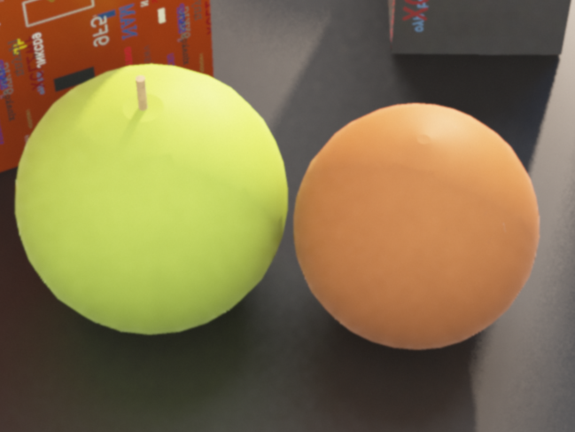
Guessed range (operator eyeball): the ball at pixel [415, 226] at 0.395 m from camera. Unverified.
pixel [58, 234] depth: 0.37 m
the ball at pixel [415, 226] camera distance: 0.361 m
